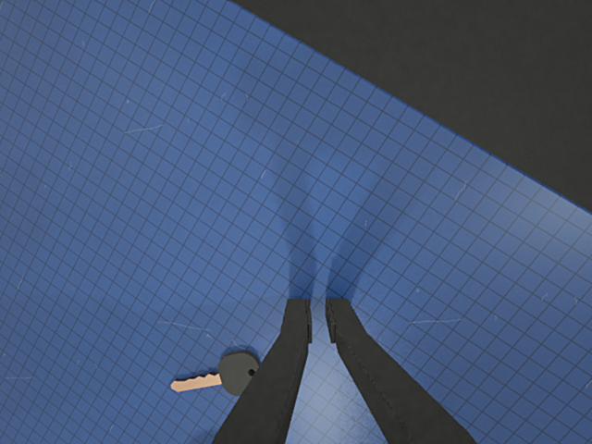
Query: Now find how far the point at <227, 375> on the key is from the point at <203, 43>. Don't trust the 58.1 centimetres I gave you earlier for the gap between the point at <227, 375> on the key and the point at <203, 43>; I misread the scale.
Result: 17 centimetres.
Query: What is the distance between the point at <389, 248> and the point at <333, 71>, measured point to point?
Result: 8.7 centimetres.
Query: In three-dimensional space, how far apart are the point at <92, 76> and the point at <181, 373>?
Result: 16.9 centimetres.
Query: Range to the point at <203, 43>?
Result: 12.2 centimetres.
